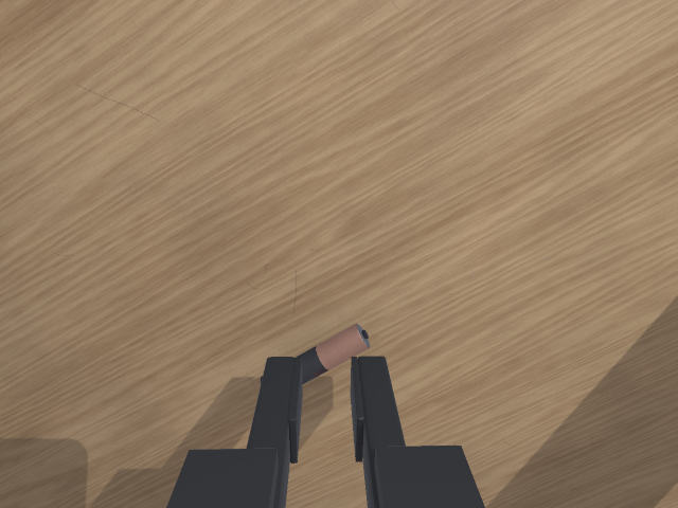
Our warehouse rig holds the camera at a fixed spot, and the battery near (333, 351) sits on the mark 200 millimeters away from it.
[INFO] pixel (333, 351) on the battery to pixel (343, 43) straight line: 142 millimeters
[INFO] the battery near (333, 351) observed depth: 200 millimeters
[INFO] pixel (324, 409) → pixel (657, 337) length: 191 millimeters
